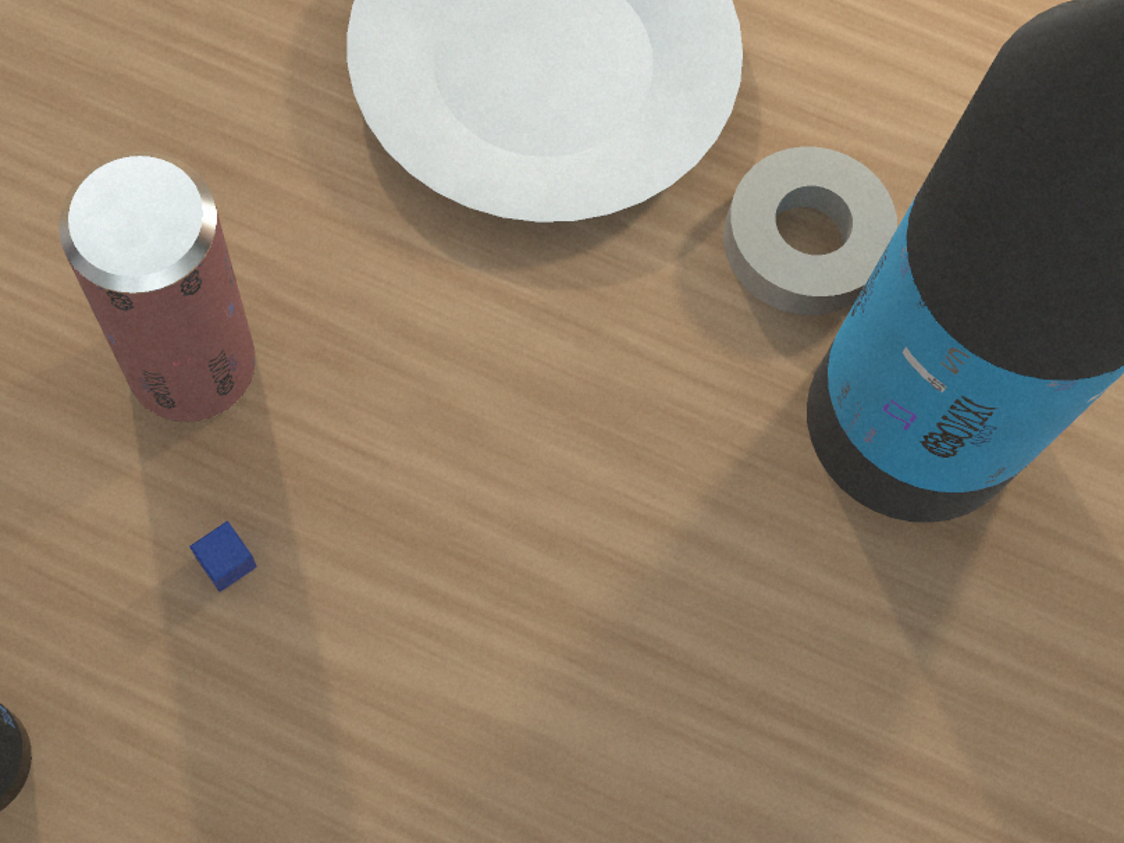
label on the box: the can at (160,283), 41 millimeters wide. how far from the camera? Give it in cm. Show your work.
Real size = 4.1 cm (your figure)
Edges: (96, 319), (229, 254)
Size in pixels = √((229 − 96)² + (319 − 254)²) = 148 px
Focal length ≈ 1660 px
Distance from the camera = focal length × real size ÷ size in pixels = 1660 × 4.1 ÷ 148 = 46.0 cm
